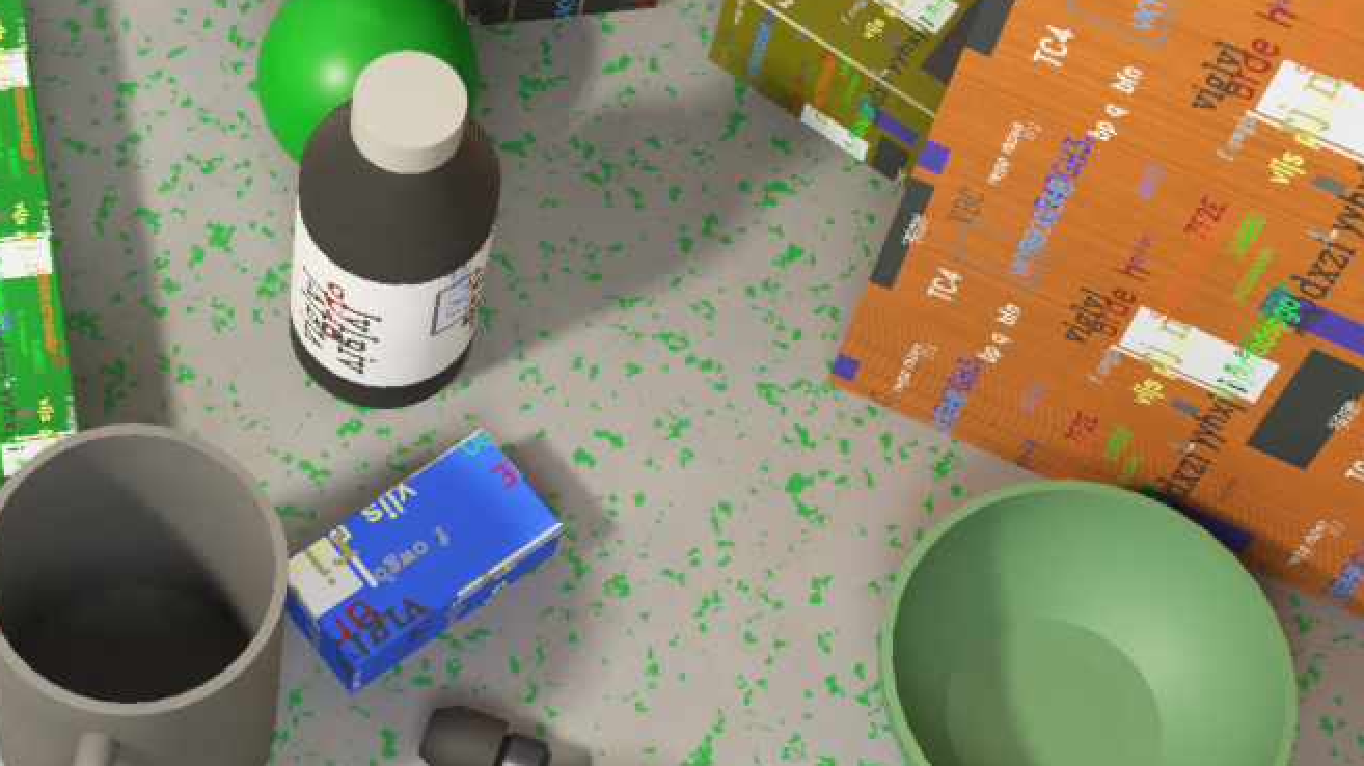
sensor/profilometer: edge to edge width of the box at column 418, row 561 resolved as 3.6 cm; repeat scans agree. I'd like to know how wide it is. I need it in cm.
3.6 cm.

